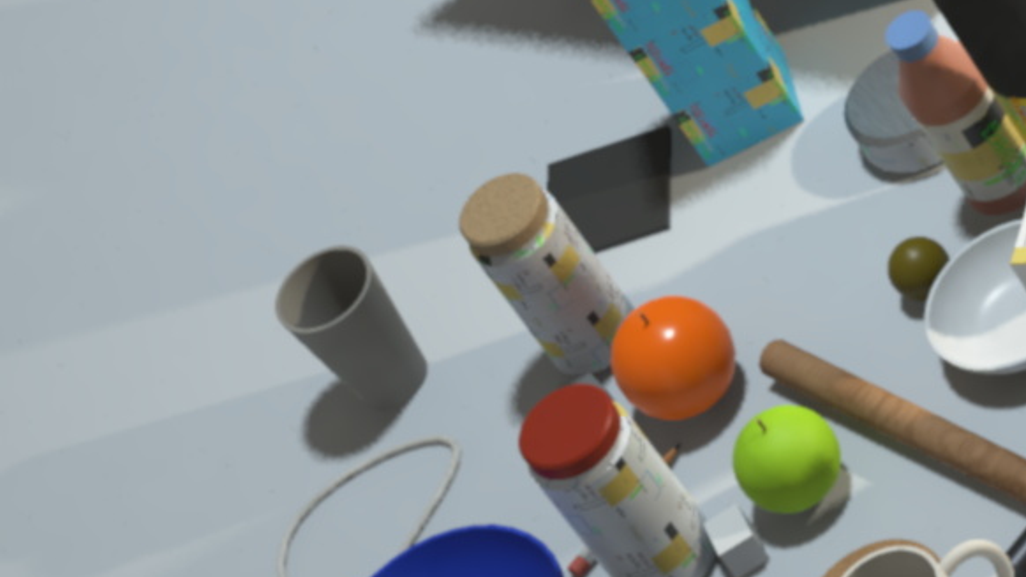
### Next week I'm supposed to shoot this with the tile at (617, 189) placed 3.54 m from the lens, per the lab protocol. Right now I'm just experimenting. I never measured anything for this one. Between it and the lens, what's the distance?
Measured from the camera, the tile at (617, 189) is 4.21 m away.

